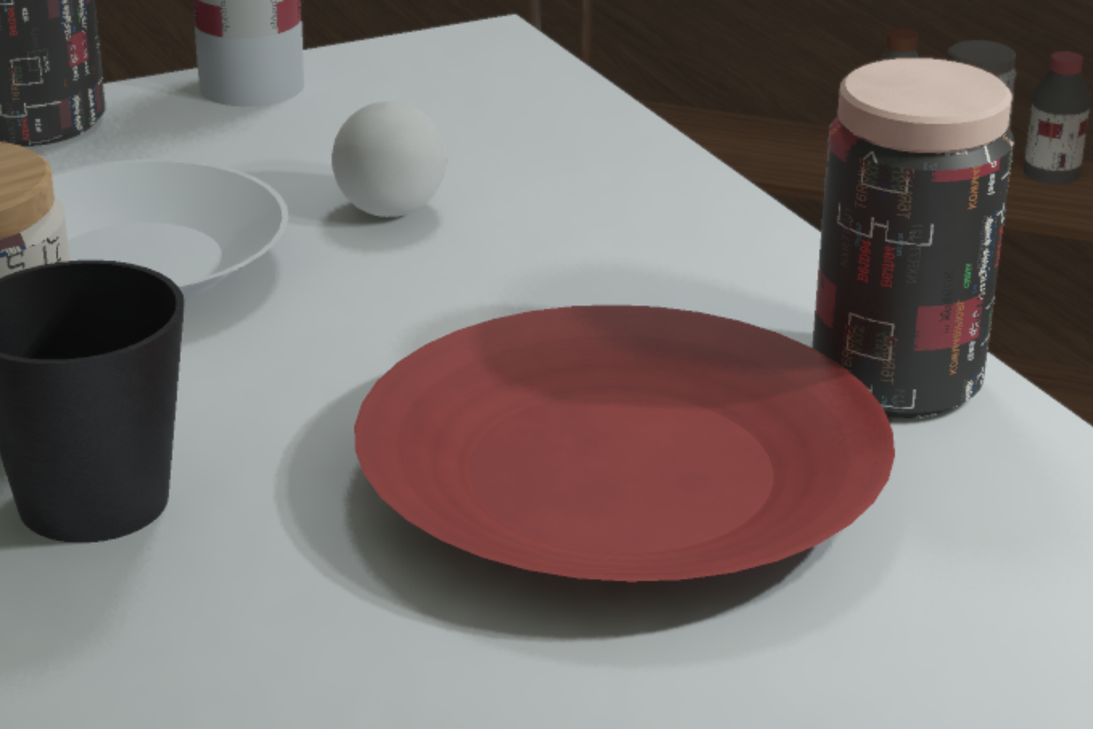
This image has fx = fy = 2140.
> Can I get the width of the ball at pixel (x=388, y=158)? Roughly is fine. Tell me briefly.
5 cm wide.
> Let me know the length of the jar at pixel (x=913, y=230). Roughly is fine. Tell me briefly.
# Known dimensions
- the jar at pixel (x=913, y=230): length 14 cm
No need to estimate: it's 14 cm.
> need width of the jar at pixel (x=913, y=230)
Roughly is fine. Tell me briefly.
7 cm
